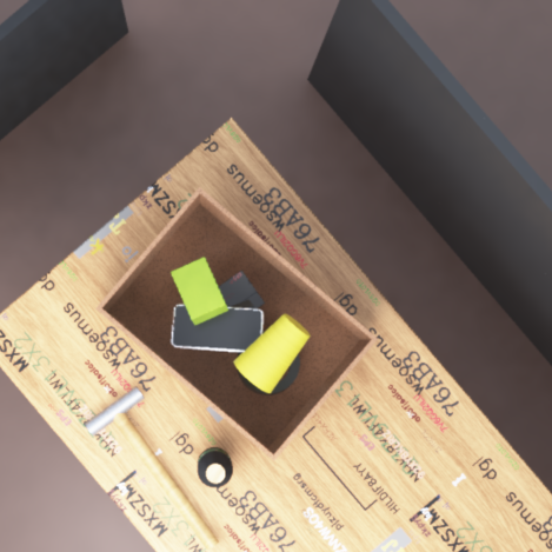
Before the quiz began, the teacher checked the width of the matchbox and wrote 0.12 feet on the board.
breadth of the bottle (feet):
0.2
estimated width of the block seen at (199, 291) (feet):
0.2
